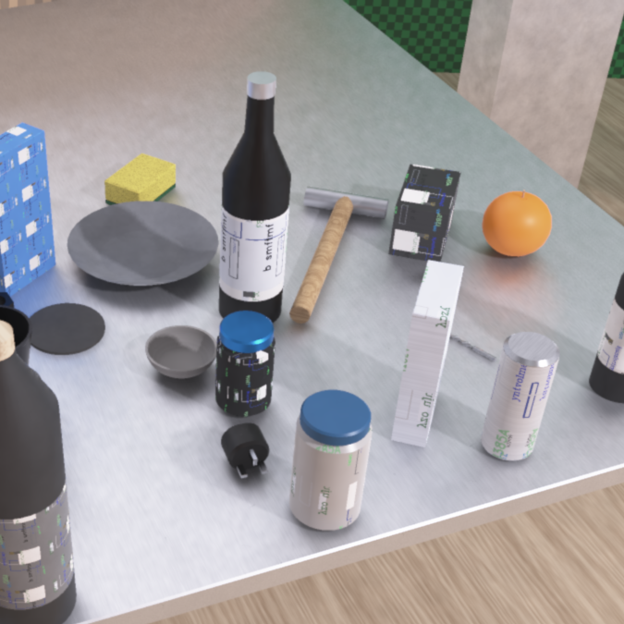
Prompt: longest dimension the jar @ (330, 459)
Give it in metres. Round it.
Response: 0.14

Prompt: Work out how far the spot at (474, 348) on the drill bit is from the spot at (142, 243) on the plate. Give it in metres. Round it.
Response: 0.44

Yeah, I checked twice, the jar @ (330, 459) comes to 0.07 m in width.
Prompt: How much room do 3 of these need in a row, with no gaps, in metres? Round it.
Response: 0.21

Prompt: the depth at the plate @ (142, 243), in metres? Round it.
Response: 1.52

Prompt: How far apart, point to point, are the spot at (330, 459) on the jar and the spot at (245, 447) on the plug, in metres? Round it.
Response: 0.13

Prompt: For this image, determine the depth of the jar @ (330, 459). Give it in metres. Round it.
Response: 1.06

